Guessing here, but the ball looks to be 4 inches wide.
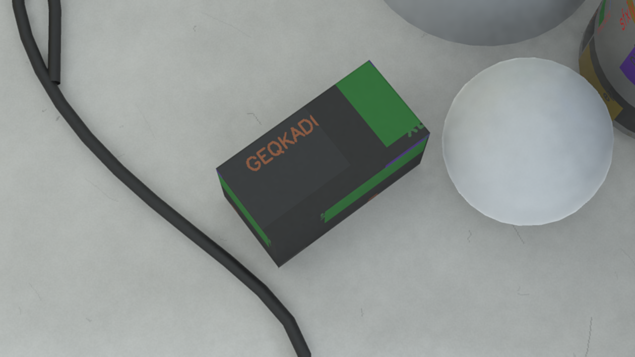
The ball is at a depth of 14.8 inches.
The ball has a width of 2.5 inches.
